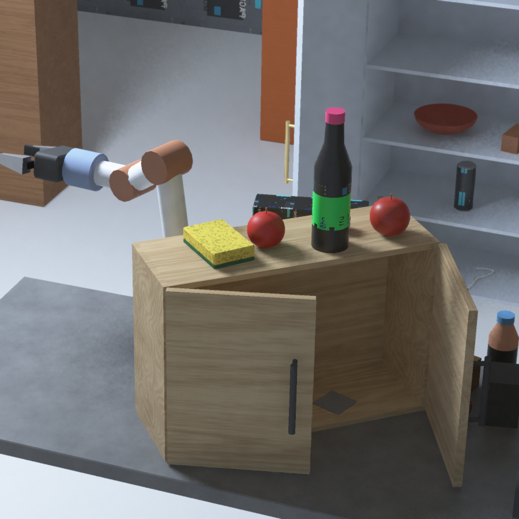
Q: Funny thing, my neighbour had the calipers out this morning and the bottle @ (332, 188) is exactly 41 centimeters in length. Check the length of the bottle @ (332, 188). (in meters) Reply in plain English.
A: 0.41 metres.
